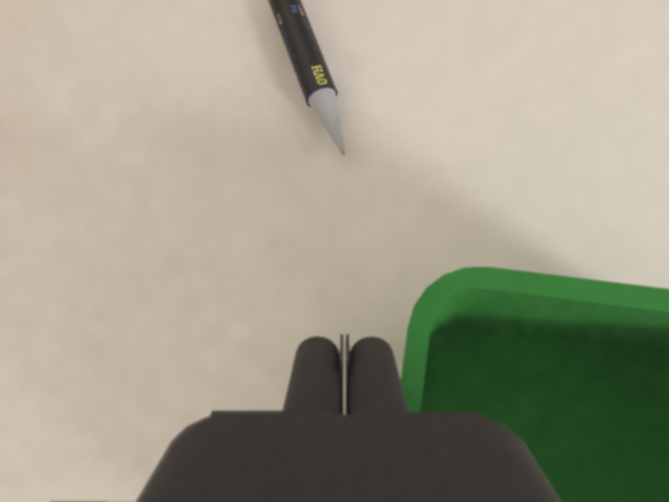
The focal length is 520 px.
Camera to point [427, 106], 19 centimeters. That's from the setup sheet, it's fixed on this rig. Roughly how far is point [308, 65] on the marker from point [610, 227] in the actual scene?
11.8 centimeters

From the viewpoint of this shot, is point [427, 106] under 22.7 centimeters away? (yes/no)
yes

